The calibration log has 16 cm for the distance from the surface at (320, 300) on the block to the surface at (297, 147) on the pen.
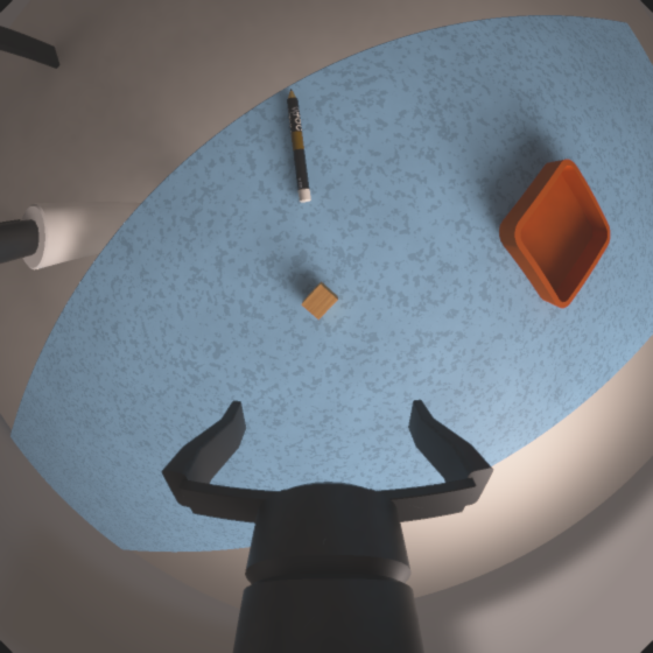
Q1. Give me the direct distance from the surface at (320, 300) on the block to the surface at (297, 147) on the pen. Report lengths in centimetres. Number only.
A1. 16

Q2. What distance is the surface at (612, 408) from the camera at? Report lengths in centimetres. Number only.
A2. 164.8

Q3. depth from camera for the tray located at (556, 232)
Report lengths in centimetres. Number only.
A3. 26

